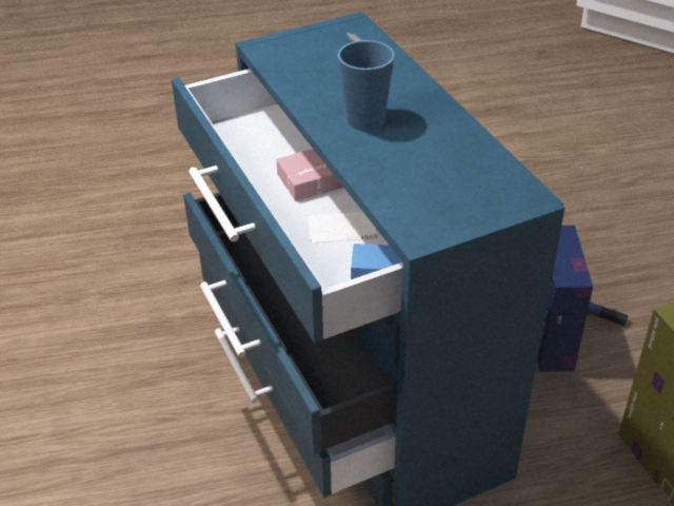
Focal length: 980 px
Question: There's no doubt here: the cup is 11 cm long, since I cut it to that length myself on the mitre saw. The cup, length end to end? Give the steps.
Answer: True size = 11.0 cm (as stated)
There's nothing to calculate: the length is 11.0 cm.
